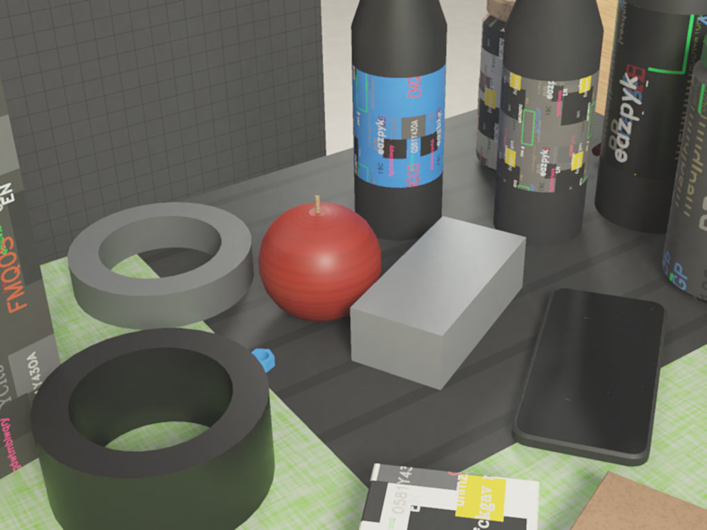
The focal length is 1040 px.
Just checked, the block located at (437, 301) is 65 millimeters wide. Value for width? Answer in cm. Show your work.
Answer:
True size = 6.5 cm (your figure)
No estimate is needed, so the answer is 6.5 cm.
